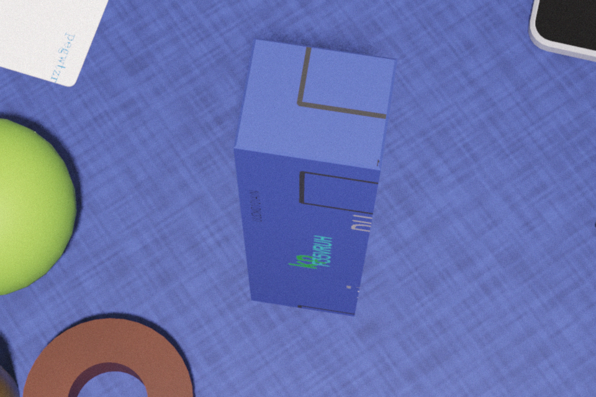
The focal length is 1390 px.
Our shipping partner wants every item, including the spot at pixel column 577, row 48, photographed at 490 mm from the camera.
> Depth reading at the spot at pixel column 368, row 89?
Approx. 416 mm
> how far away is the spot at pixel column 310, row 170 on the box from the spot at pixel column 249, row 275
Approx. 135 mm
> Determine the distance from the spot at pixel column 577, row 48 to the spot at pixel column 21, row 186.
Approx. 250 mm
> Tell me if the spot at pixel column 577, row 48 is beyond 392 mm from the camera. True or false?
True
